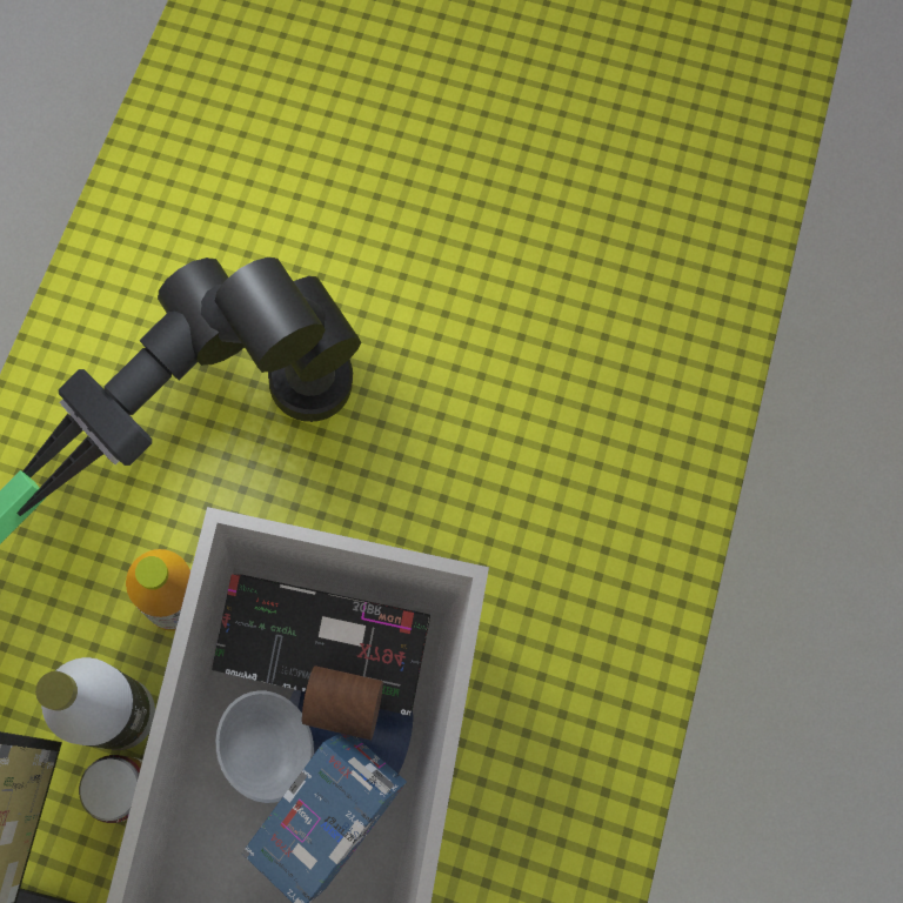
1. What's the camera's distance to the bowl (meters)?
around 1.022 metres
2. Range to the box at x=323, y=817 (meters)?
around 0.933 metres
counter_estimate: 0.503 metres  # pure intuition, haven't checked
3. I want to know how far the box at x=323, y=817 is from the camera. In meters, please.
around 0.933 metres
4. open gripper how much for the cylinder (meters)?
around 0.065 metres
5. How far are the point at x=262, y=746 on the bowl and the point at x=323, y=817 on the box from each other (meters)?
around 0.112 metres
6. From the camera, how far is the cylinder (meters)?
around 0.96 metres
